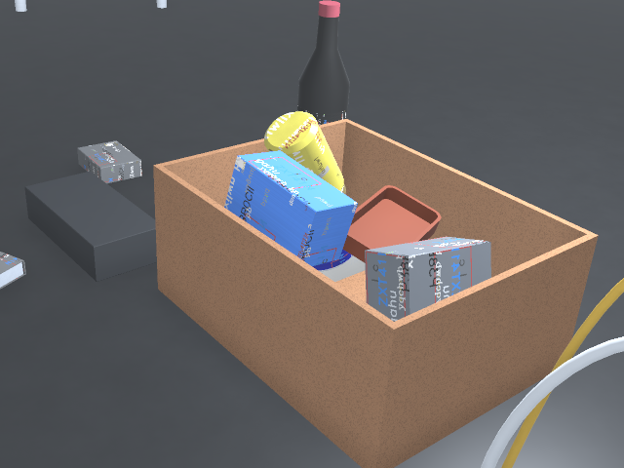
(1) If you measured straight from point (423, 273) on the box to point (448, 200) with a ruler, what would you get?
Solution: Approximately 21.5 centimeters.
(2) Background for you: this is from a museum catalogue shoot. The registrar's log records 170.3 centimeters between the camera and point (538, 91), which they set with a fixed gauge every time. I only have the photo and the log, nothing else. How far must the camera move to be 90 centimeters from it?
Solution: It works out to 80.3 centimeters.
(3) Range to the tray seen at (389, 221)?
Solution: 88.5 centimeters from the camera.
